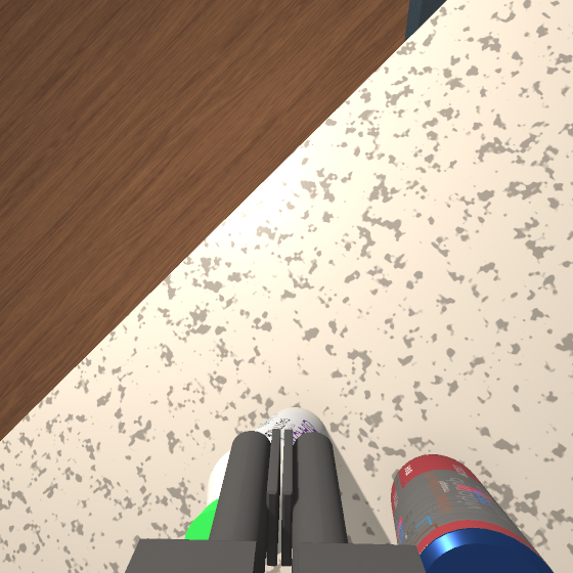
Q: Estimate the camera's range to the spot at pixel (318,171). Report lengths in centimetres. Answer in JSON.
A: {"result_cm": 33.1}
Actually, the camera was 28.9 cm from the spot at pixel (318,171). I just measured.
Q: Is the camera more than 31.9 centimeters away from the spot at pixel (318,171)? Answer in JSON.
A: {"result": false}
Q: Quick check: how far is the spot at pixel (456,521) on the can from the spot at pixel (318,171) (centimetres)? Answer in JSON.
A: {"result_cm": 23.4}
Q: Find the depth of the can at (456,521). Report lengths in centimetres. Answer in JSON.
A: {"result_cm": 15.3}
